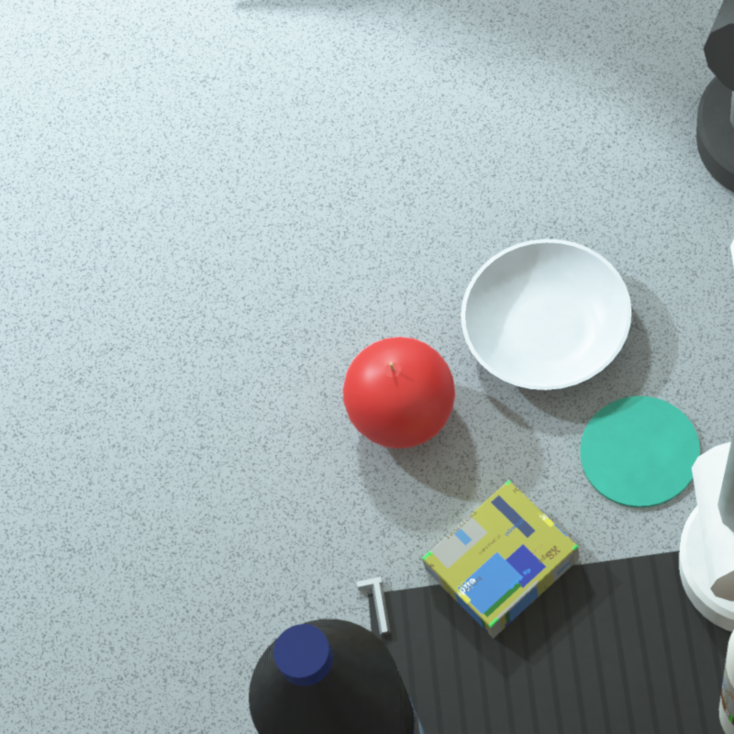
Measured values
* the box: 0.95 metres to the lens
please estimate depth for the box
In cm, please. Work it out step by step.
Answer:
Depth = 95.0 cm, as given
No estimate is needed, so the answer is 95.0 cm.
